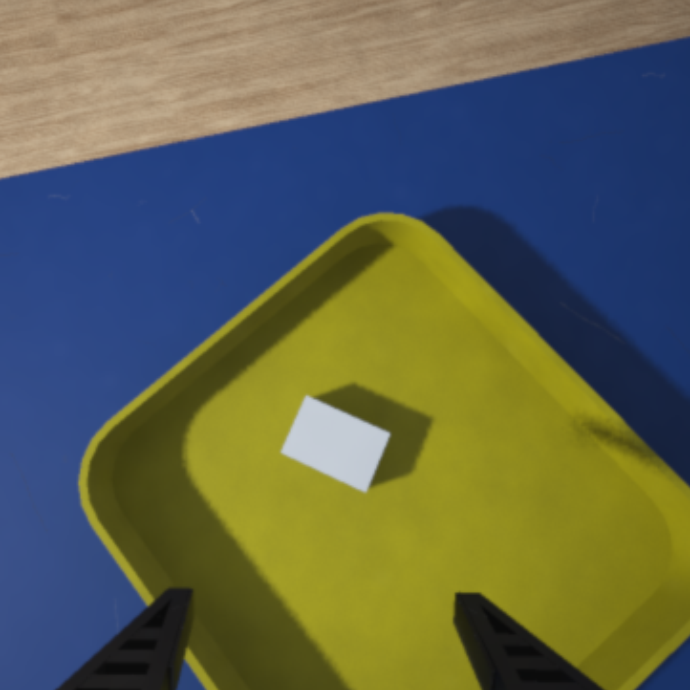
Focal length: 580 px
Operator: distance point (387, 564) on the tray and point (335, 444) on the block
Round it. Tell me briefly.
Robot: The distance from point (387, 564) on the tray to point (335, 444) on the block is 6 cm.
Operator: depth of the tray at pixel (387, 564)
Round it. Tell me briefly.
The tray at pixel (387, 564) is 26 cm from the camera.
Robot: Along the camera's viewing axis, the tray at pixel (387, 564) is 26 cm out.
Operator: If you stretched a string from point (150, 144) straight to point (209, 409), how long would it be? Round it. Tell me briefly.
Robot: The Euclidean distance from point (150, 144) to point (209, 409) measures 105 cm.
